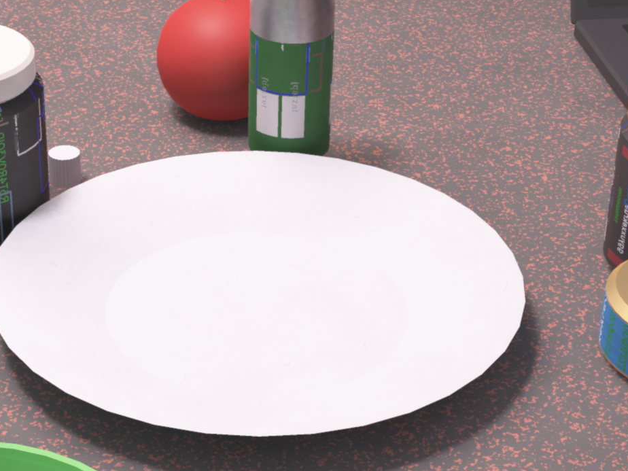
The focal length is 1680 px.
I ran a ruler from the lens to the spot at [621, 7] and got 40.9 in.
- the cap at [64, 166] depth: 33.4 in
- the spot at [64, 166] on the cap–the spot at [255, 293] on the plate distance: 5.6 in
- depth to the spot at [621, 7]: 40.9 in
